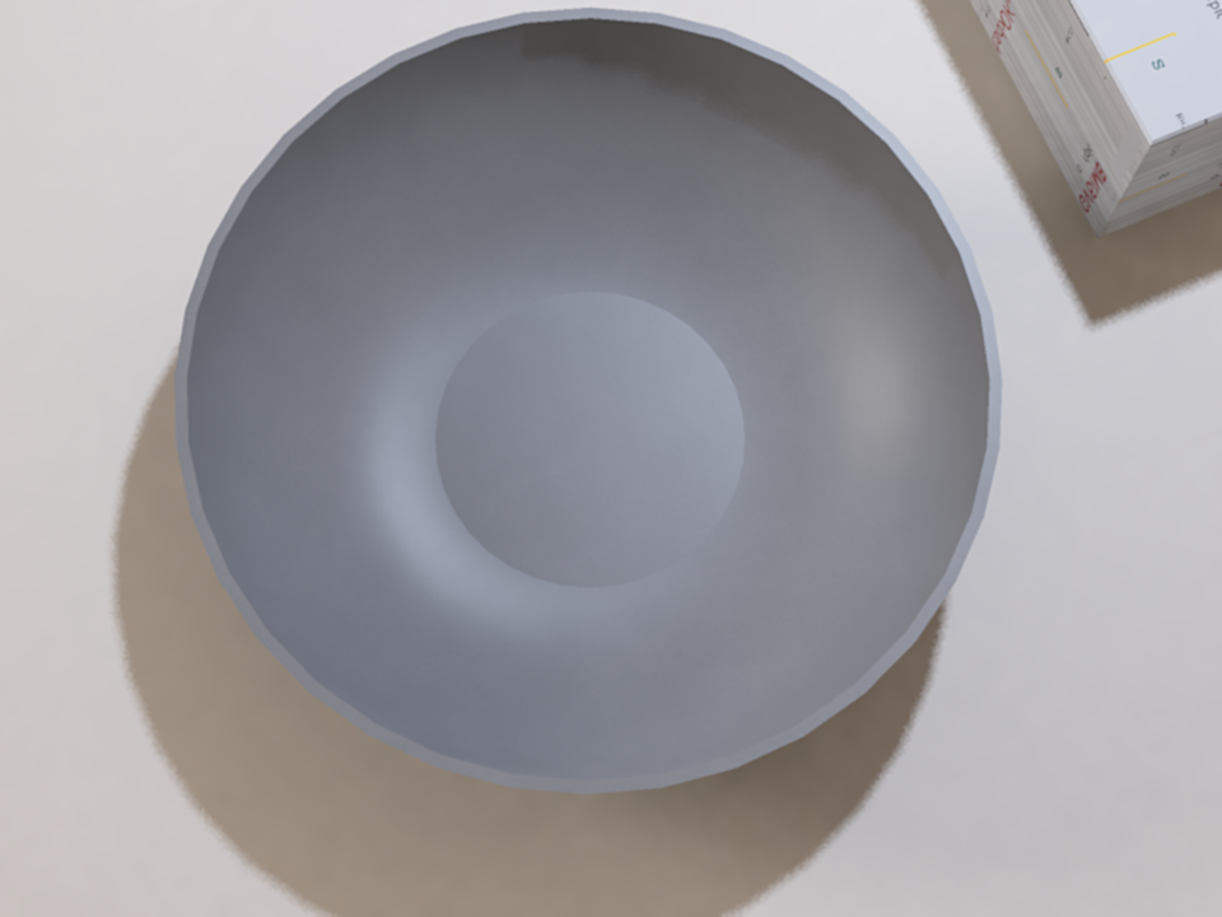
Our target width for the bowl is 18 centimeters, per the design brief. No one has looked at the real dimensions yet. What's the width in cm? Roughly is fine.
20

